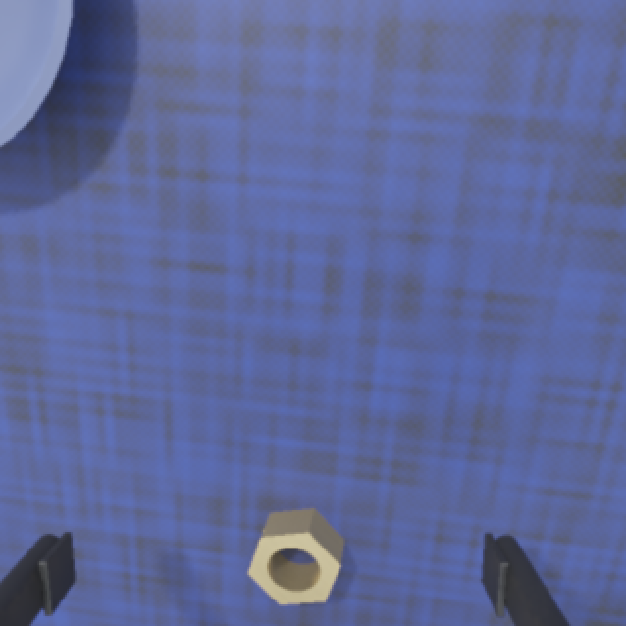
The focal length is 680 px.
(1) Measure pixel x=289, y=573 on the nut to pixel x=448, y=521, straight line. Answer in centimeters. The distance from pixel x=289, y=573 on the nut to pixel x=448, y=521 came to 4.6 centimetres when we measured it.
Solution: 4.6 centimetres
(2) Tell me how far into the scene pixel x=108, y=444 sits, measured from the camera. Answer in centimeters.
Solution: roughly 18.2 centimetres
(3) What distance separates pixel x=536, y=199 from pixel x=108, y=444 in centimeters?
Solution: roughly 12.4 centimetres
